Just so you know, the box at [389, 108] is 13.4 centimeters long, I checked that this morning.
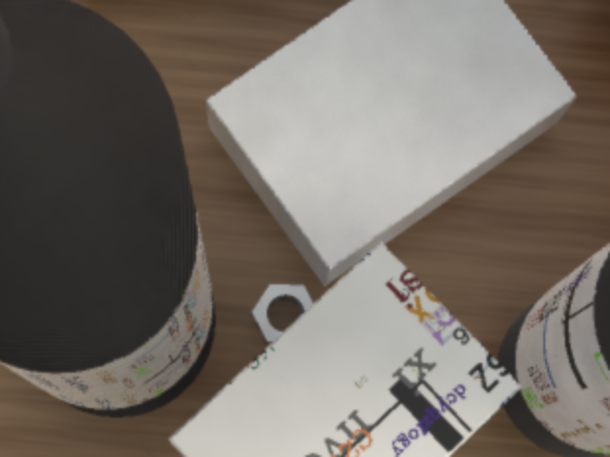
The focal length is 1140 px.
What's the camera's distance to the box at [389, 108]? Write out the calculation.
True size = 13.4 cm (given)
Edges: (260, 196), (515, 17)
Size in pixels = √((515 − 260)² + (196 − 17)²) = 312 px
Distance from the camera = focal length × true size / size in pixels = 1140 × 13.4 / 312 = 49.0 cm
